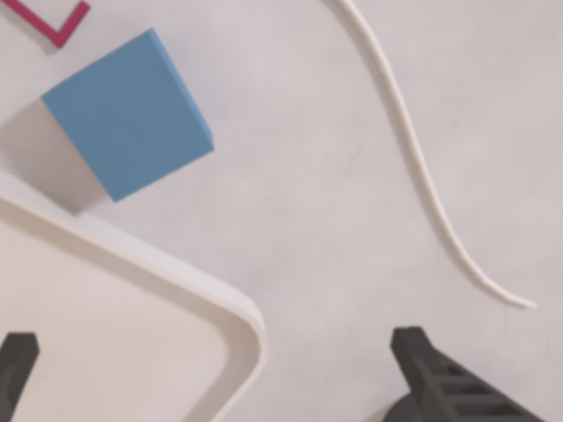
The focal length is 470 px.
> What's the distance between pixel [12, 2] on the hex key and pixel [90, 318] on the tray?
0.175 m
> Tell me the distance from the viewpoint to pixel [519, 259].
0.308 m
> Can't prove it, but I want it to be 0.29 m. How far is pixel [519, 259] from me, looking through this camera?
0.308 m
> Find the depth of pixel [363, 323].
0.309 m
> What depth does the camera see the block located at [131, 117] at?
0.197 m
